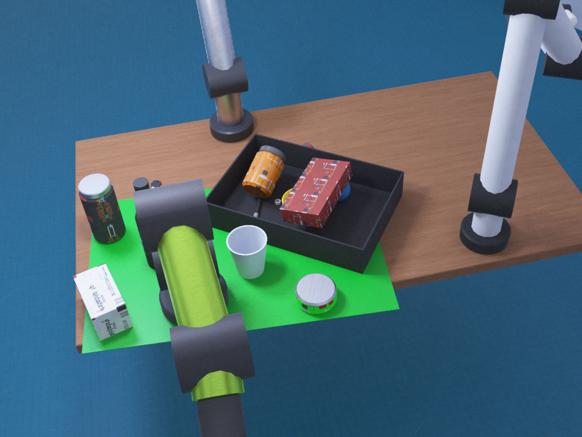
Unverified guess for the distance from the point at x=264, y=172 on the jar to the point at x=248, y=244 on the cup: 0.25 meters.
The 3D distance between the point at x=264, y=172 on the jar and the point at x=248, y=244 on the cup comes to 0.19 meters.
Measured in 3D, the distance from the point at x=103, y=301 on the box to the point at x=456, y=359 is 1.13 meters.
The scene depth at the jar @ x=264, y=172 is 1.64 meters.
